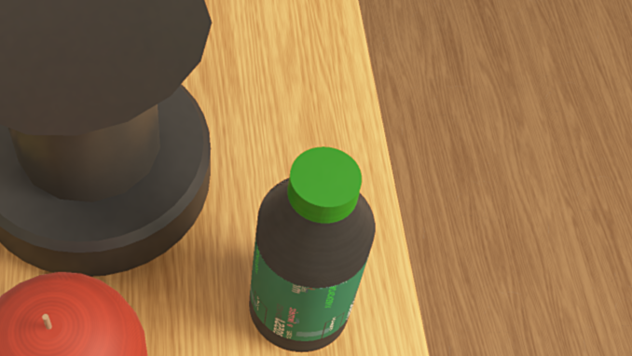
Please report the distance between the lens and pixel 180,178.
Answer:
The depth is 46.8 cm.
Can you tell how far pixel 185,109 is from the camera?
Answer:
Somewhere near 49.3 cm.
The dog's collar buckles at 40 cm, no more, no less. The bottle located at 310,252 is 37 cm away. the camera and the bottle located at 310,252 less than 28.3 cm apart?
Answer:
Nope.
